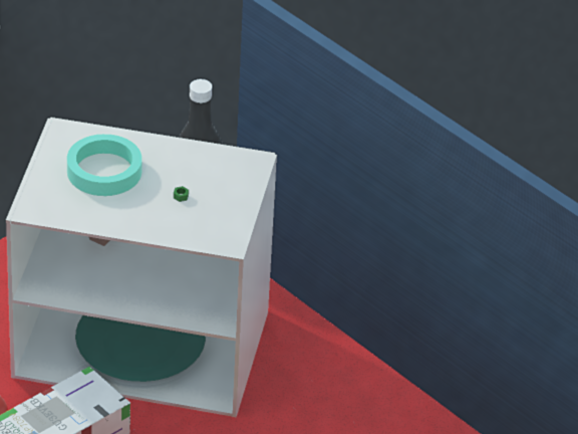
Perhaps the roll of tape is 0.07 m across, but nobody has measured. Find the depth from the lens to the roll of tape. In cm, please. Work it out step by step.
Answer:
Real size ≈ 9.8 cm
Edge pixels: (67, 164), (140, 164)
Apparent size = 140 - 67 = 73 px
Focal length ≈ 2830 px
Depth = focal length * real size / apparent size = 2830 * 9.8 / 73 = 379.9 cm
